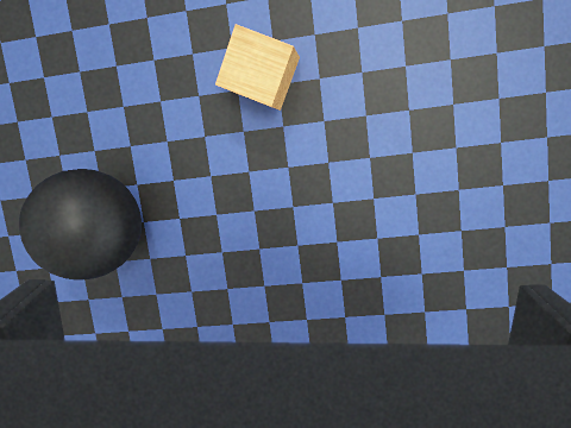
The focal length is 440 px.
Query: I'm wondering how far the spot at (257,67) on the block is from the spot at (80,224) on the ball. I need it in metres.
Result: 0.111 m.
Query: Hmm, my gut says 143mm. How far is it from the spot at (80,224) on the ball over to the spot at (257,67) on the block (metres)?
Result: 0.111 m.
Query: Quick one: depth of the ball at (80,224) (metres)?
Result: 0.208 m.
